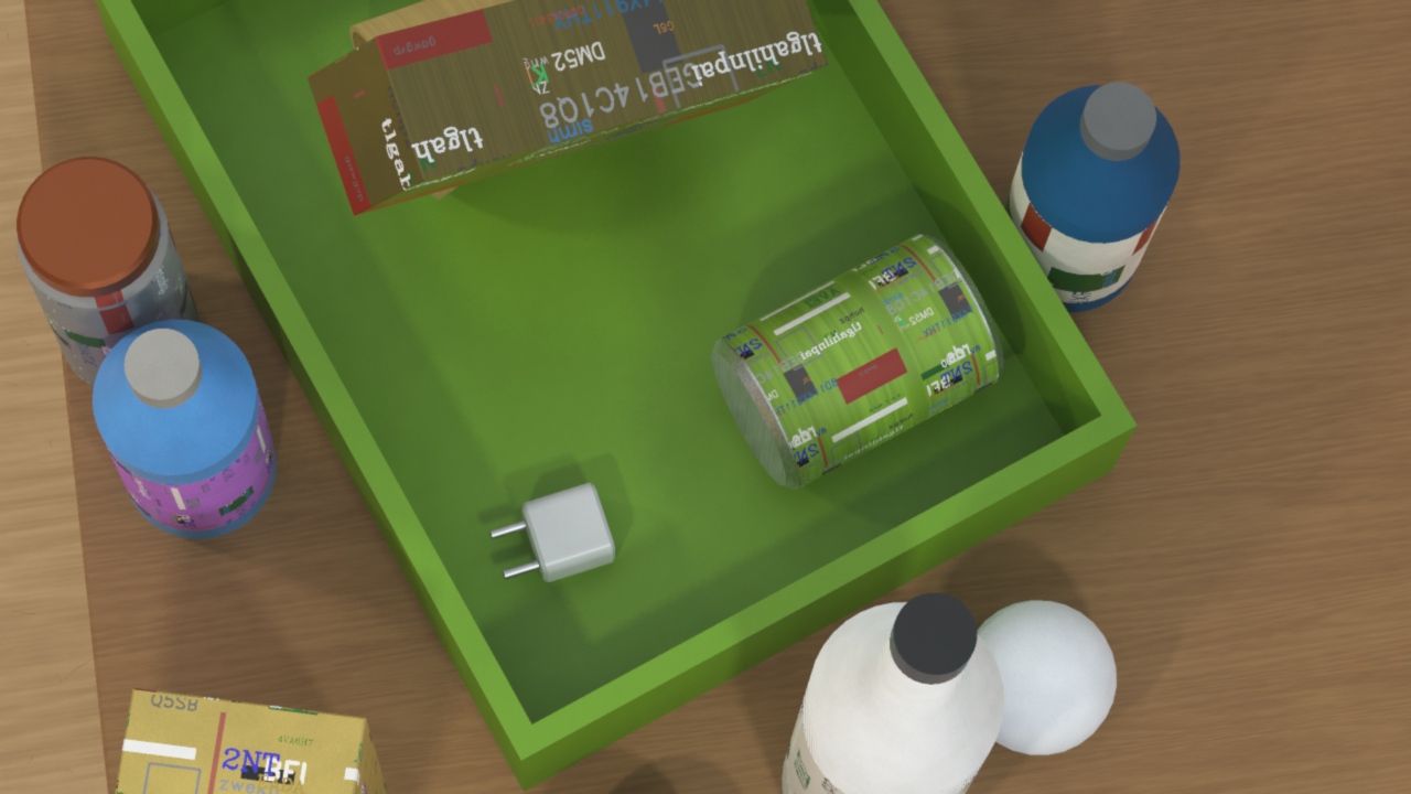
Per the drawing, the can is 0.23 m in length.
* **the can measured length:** 0.23 m
